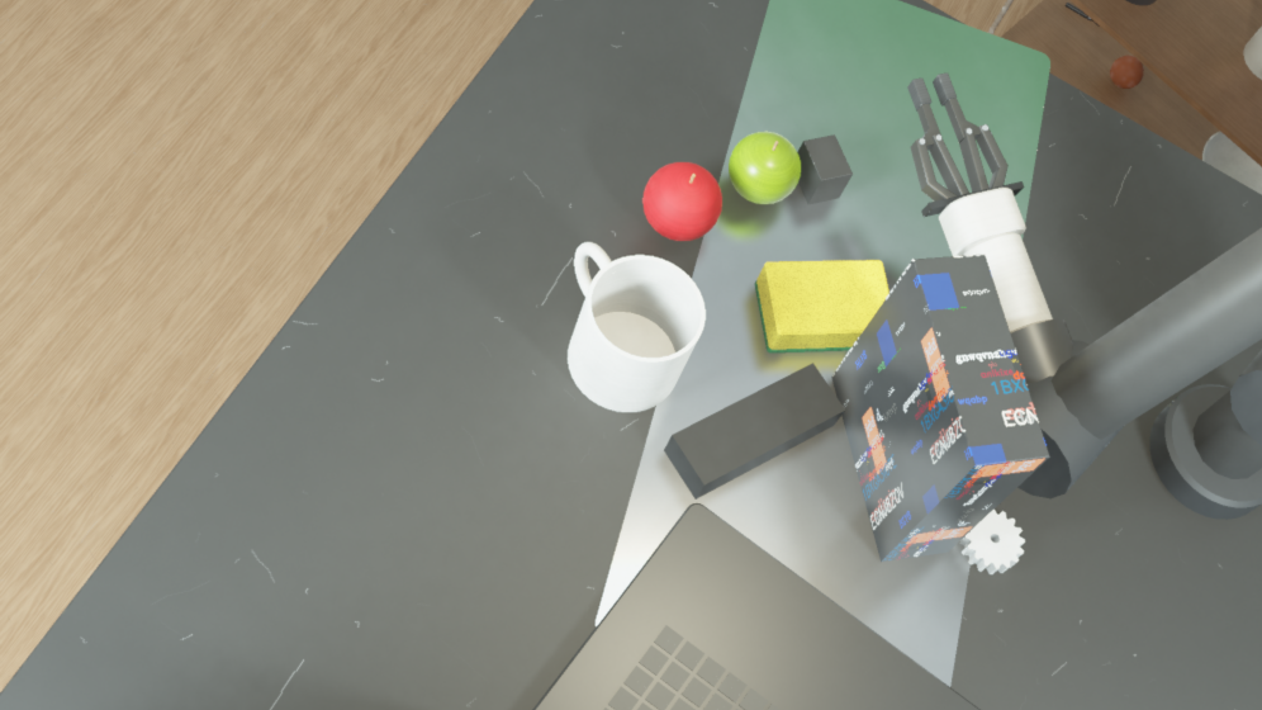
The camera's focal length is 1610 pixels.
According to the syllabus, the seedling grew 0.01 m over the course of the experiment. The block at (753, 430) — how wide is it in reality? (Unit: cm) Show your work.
Depth ≈ 123.5 cm
Opposite edges: (738, 400), (769, 458)
Apparent size = √((769 − 738)² + (458 − 400)²) = 66 px
True size = depth × apparent size / focal length = 123.5 × 66 / 1610 = 5.1 cm
